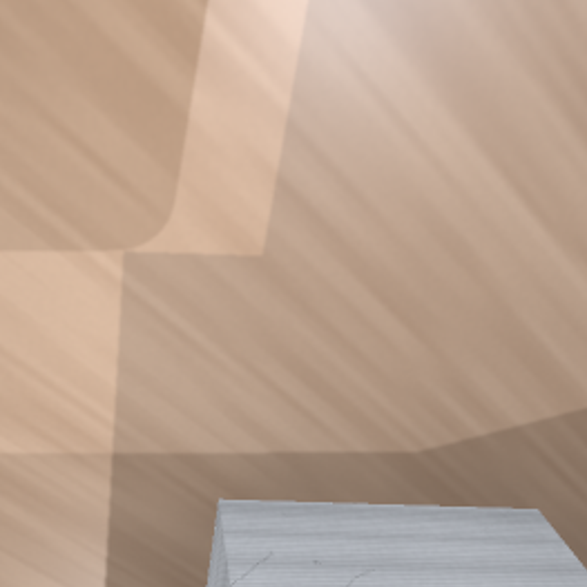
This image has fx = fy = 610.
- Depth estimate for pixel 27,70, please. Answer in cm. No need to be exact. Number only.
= 5
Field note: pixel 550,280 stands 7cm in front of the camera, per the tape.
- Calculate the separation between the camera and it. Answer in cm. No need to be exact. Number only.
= 7
